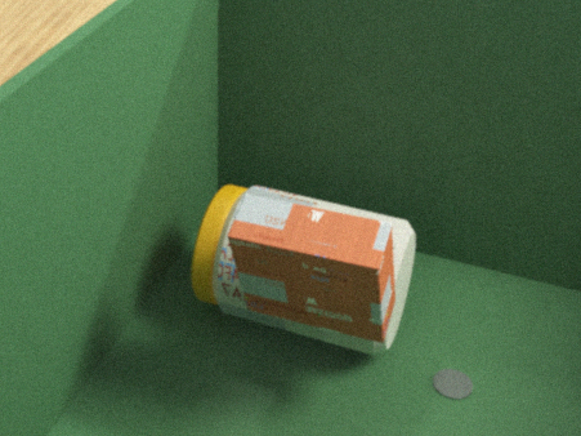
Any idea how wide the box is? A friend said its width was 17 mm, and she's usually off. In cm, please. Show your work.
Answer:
Depth ≈ 49.1 cm
Endpoints: (231, 252), (393, 284)
Size in pixels = √((393 - 231)² + (284 - 252)²) = 165 px
Focal length ≈ 920 px
True size = depth · size in pixels / focal length = 49.1 · 165 / 920 = 8.8 cm
